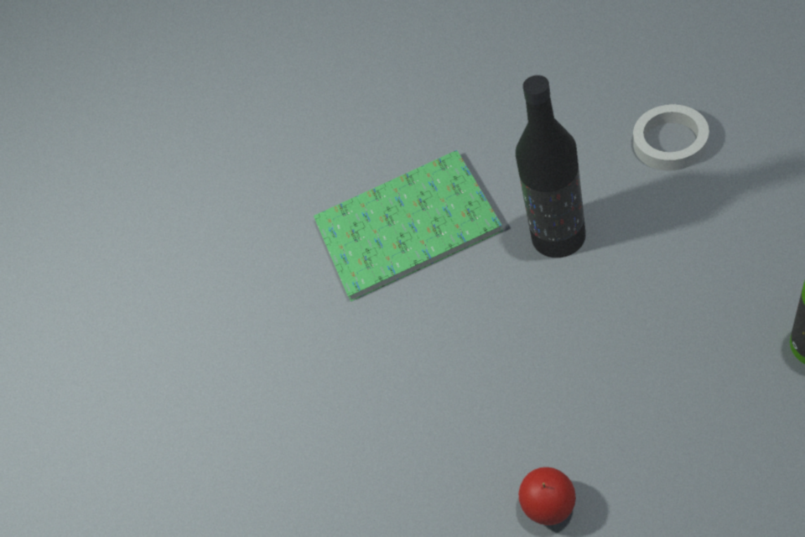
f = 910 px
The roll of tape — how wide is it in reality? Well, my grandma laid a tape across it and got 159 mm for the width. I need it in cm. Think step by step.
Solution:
Actual size ≈ 15.9 cm, as given
So the width is 15.9 cm.
